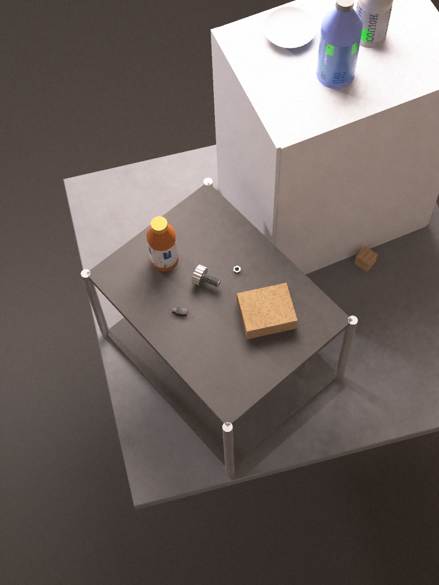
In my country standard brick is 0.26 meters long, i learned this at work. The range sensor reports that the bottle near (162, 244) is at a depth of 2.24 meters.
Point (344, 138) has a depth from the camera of 2.2 meters.
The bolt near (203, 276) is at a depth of 2.31 meters.
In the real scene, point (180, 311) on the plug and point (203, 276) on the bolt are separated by 0.1 meters, point to point.
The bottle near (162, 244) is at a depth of 2.24 meters.
